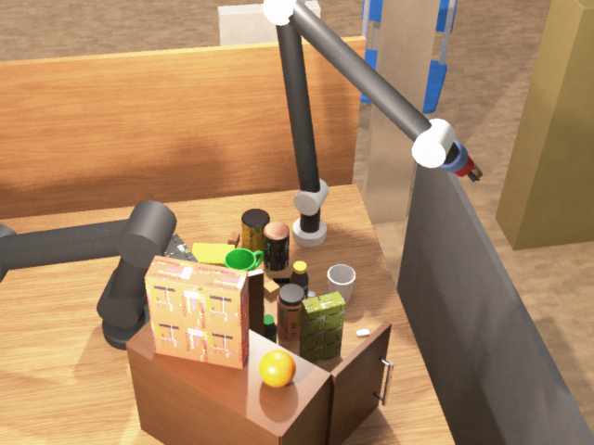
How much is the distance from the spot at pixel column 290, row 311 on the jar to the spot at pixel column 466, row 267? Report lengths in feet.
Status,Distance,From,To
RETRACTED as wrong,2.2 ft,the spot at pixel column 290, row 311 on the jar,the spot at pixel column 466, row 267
1.7 ft

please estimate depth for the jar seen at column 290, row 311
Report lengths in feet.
6.1 ft

